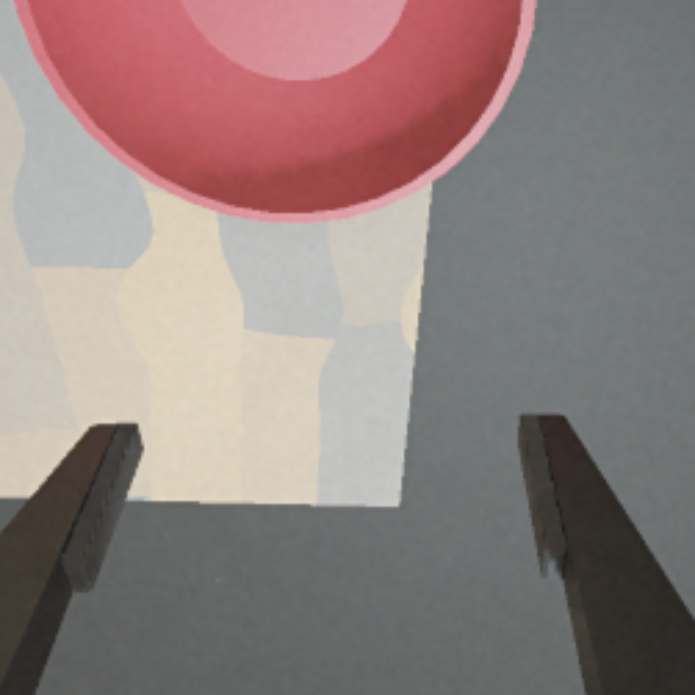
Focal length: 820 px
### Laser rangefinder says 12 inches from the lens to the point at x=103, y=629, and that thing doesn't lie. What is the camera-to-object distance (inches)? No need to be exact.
12 inches

